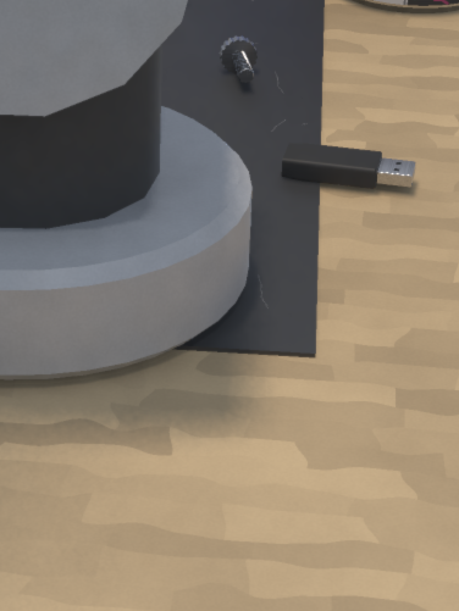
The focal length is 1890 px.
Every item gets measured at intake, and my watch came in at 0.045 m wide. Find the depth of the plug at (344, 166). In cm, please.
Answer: Measured from the camera, the plug at (344, 166) is 64.4 cm away.
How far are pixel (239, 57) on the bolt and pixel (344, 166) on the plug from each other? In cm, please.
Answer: Measured point to point, pixel (239, 57) on the bolt and pixel (344, 166) on the plug are 9.7 cm apart.
